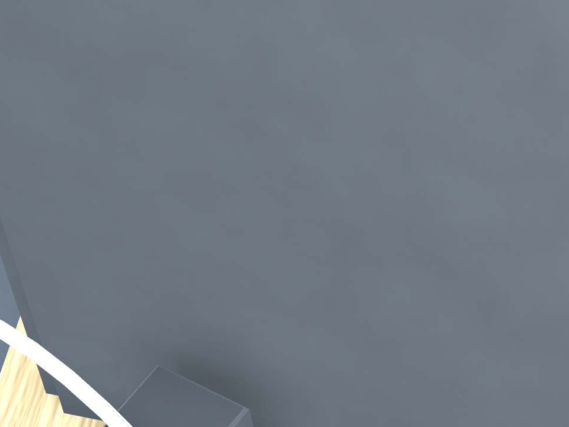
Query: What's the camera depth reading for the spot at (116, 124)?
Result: ~100.8 centimetres
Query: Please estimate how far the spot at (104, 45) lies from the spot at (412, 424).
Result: ~27.8 centimetres
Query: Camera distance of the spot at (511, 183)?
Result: ~94.9 centimetres
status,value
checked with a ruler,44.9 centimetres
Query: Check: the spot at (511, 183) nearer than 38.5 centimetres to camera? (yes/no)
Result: no
